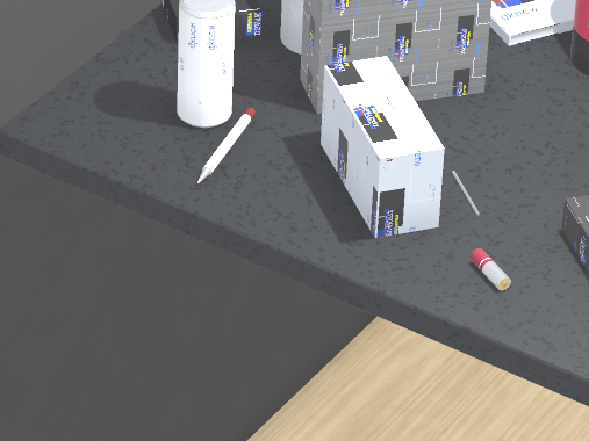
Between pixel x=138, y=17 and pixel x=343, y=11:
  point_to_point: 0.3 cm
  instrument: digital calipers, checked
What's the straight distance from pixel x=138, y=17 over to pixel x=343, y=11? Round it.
That 0.3 cm doesn't fit this picture. I'd estimate 0.3 meters.
